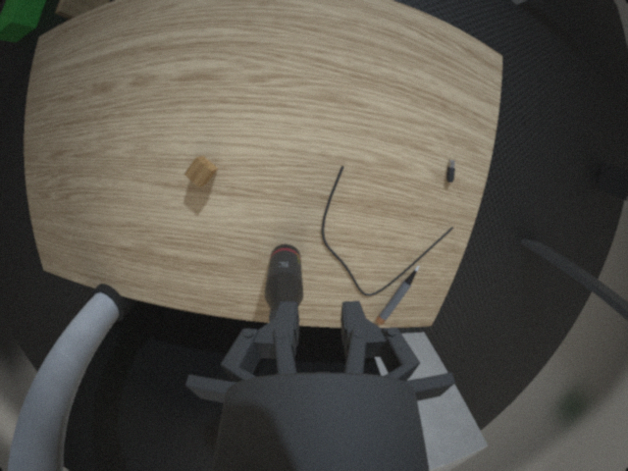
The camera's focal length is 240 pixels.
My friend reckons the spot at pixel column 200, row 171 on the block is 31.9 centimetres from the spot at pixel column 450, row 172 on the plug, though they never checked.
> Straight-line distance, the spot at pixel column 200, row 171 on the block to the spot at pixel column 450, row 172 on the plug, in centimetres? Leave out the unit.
36.5
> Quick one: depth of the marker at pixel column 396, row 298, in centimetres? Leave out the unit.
40.4
